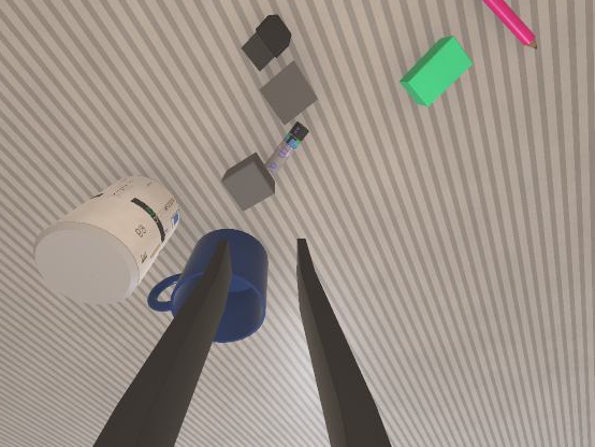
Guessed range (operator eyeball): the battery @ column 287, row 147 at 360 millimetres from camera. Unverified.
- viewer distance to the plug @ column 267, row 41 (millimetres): 224
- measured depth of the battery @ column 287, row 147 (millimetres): 263
